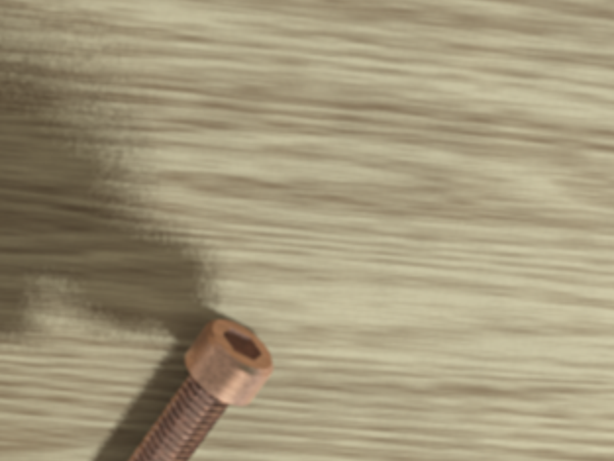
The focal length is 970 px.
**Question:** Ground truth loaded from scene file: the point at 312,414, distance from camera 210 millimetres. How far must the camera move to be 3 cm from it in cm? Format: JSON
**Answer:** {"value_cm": 18}

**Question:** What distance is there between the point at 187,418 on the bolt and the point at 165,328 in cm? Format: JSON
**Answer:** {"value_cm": 1.8}

